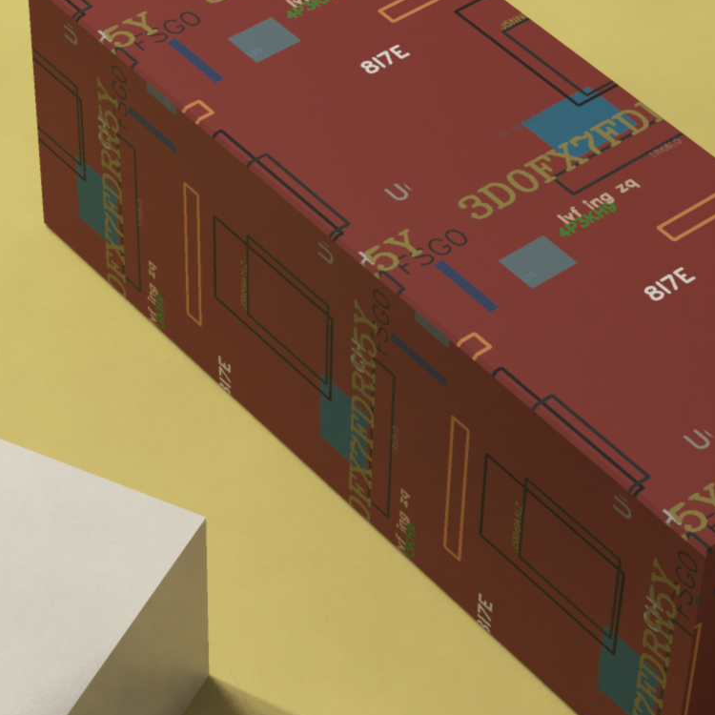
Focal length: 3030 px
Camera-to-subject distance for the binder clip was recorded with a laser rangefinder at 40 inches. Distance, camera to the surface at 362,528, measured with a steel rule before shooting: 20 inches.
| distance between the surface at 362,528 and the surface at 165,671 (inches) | 2 |
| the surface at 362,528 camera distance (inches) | 20 |
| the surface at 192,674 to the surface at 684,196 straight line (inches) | 4 |
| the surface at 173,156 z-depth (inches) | 20 |
